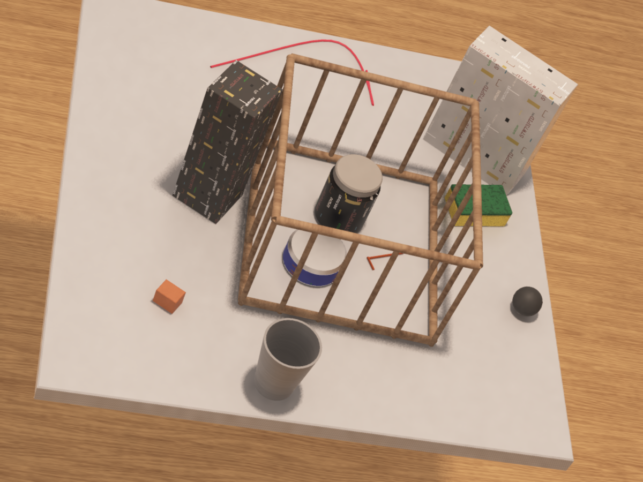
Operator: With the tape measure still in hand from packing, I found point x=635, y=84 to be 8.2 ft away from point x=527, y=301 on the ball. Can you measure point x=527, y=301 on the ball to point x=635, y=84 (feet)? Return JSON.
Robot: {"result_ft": 8.2}
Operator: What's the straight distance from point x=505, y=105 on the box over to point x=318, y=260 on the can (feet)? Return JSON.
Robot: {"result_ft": 1.6}
